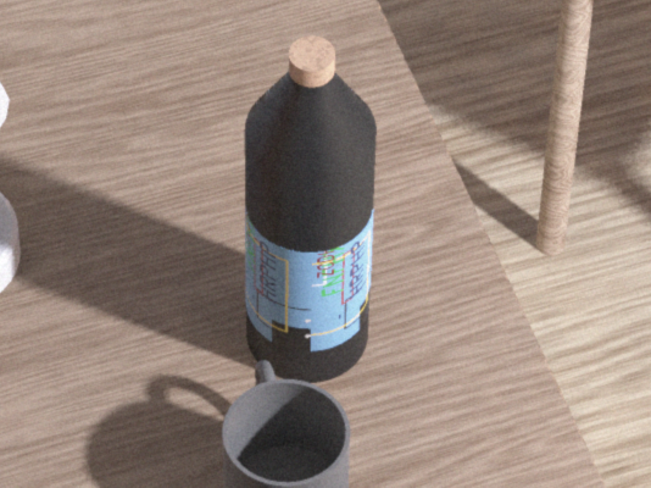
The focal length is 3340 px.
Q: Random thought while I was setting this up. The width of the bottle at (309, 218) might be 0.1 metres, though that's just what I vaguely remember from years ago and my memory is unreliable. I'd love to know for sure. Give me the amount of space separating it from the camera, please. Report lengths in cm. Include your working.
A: Physical size ≈ 8.6 cm
Edges: (245, 209), (372, 209)
Size in the image = 372 − 245 = 127 px
Depth = focal length × physical size ÷ size in the image = 3340 × 8.6 ÷ 127 = 226.2 cm
